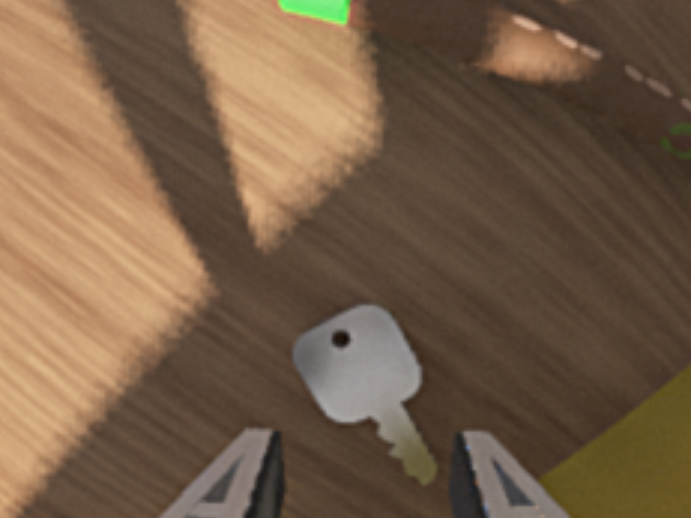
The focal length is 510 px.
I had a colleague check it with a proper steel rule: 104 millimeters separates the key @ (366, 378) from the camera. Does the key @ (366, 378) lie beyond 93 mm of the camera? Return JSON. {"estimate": true}
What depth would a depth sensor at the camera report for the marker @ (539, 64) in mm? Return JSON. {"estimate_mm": 81}
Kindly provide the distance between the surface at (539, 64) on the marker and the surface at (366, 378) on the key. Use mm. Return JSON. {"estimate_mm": 70}
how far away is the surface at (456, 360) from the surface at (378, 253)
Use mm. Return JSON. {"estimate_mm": 28}
